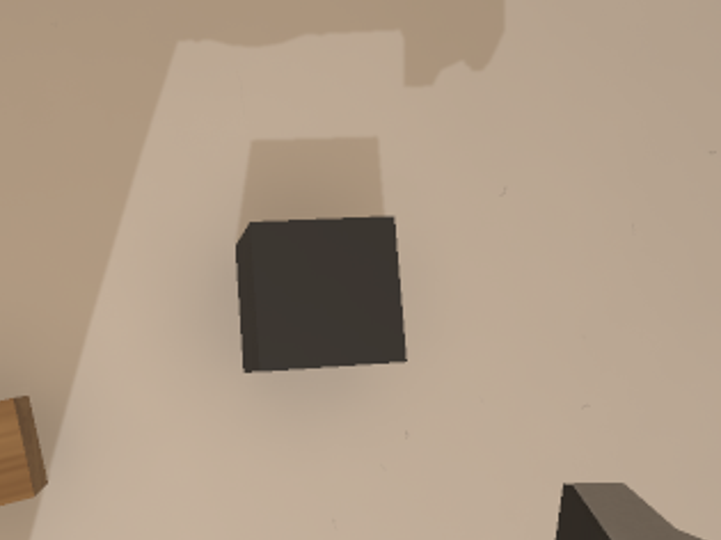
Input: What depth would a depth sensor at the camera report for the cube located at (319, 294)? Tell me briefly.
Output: Estimated at 22.9cm.
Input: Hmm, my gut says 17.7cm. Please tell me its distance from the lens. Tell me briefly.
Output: 22.9cm or so.
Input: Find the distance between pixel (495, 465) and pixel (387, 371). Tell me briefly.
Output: Straight line: 5cm.
